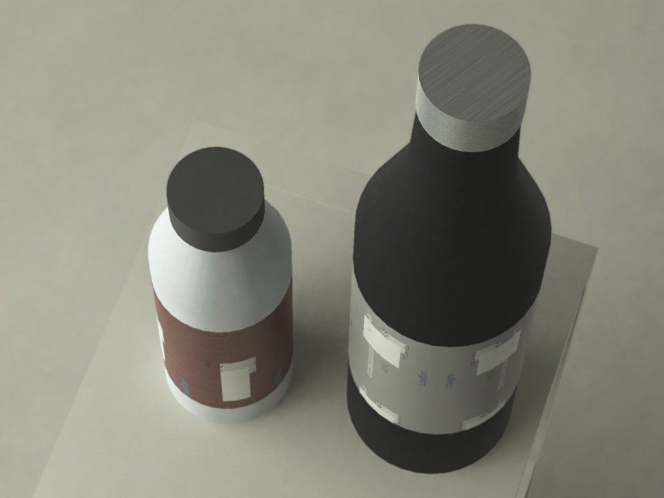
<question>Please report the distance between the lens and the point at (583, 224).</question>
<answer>About 1261 millimetres</answer>
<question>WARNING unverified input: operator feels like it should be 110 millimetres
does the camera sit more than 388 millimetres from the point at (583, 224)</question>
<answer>Yes</answer>
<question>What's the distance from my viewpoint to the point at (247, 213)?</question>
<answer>About 666 millimetres</answer>
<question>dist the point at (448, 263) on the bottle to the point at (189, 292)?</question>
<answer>About 98 millimetres</answer>
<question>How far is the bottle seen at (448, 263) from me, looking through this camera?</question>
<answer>About 637 millimetres</answer>
